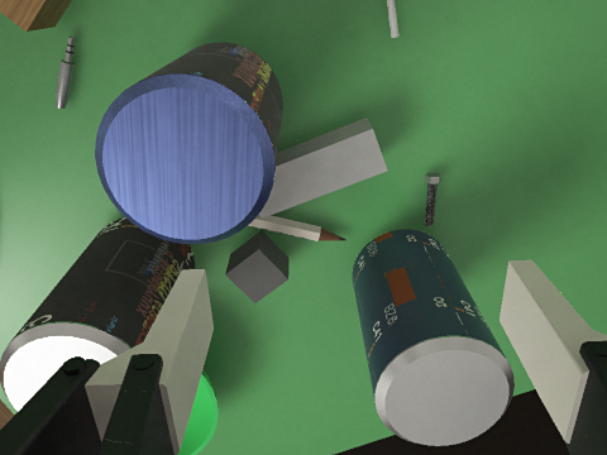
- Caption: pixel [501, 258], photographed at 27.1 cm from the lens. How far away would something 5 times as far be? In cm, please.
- 135.5 cm
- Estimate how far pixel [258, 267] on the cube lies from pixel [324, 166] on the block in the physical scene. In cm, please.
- approximately 5.8 cm
